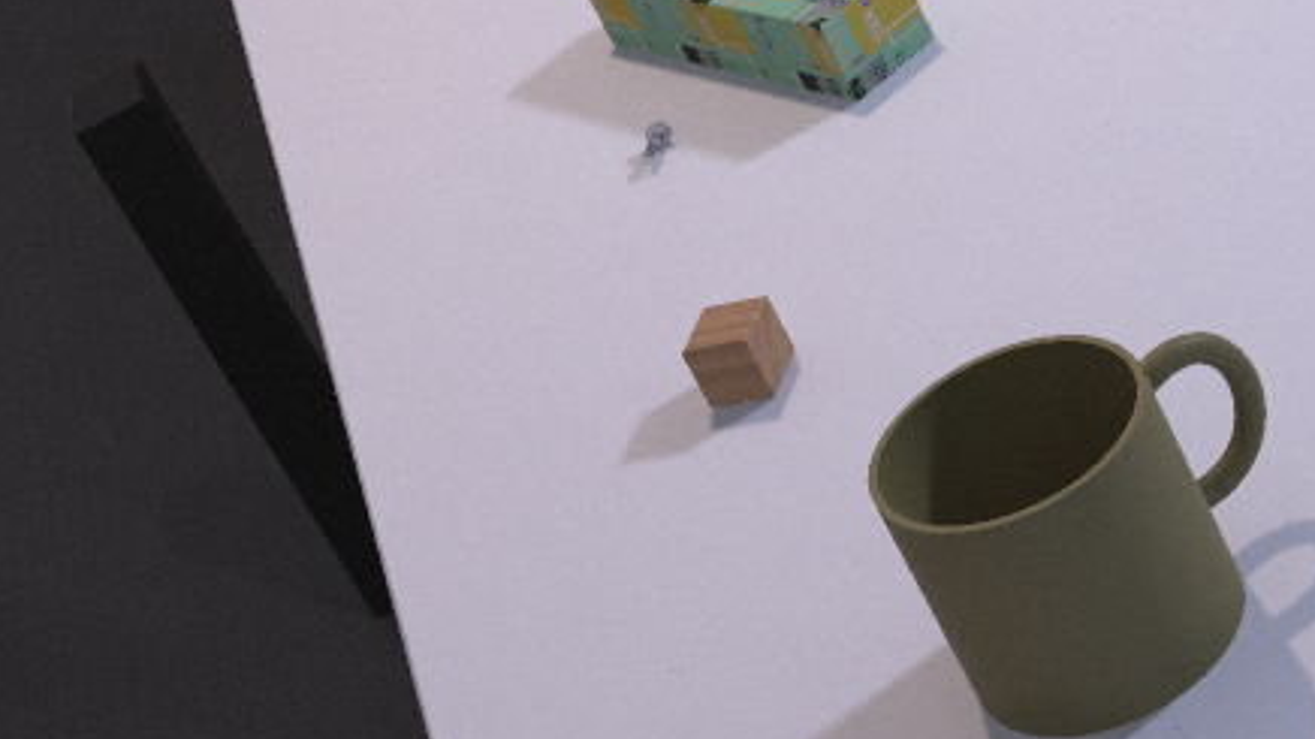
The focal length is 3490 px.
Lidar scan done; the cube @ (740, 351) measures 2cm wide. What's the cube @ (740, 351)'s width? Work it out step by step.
Real size = 2.0 cm, as given
There's nothing to calculate: the width is 2.0 cm.
